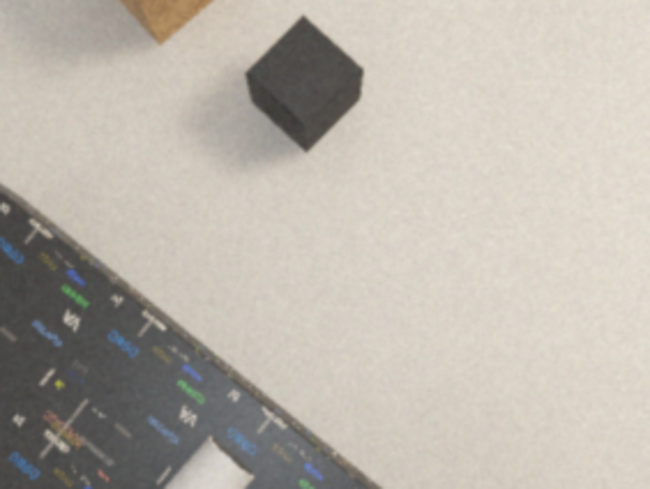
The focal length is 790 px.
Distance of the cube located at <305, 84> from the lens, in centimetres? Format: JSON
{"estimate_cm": 30.7}

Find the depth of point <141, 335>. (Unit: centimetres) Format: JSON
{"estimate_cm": 25.5}

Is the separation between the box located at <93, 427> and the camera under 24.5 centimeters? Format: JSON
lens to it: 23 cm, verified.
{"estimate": true}

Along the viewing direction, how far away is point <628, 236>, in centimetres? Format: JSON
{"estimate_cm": 30.5}

